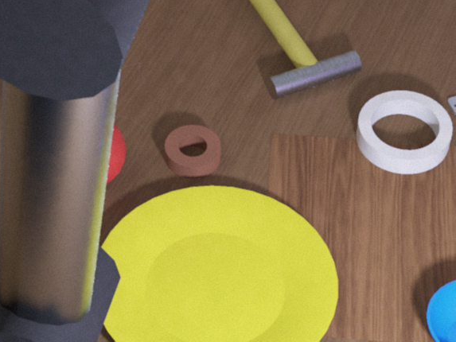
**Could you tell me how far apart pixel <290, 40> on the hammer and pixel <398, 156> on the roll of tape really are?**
About 0.21 m

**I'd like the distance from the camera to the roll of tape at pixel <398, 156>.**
About 1.55 m

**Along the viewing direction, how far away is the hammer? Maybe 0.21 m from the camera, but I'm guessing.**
About 1.67 m

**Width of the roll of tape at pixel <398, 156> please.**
About 0.1 m

